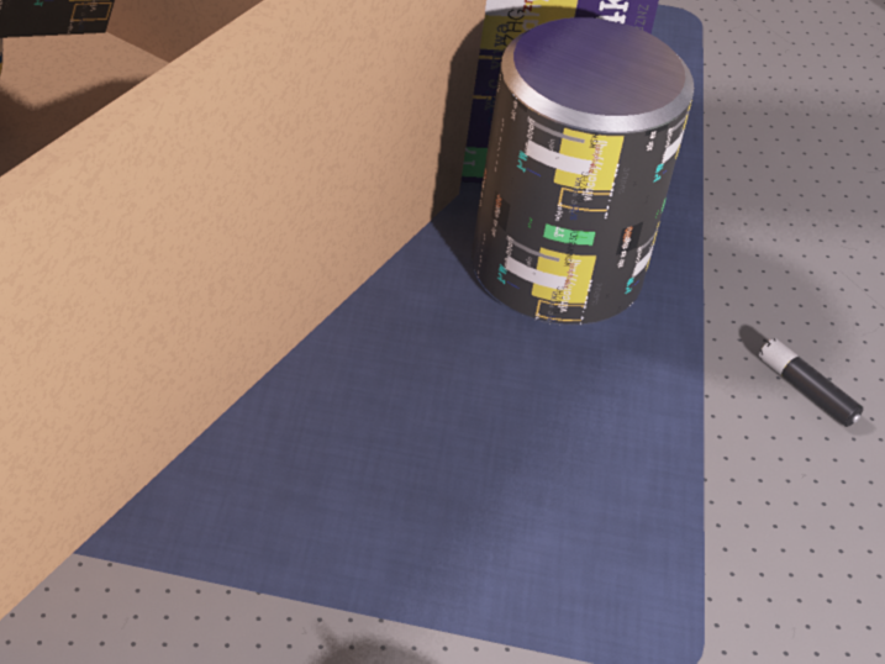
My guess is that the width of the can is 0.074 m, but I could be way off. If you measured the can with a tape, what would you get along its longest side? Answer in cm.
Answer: approx. 12.6 centimeters
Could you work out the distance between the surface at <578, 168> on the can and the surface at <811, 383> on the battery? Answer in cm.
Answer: approx. 13.2 centimeters
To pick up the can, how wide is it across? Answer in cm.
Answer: approx. 7.2 centimeters
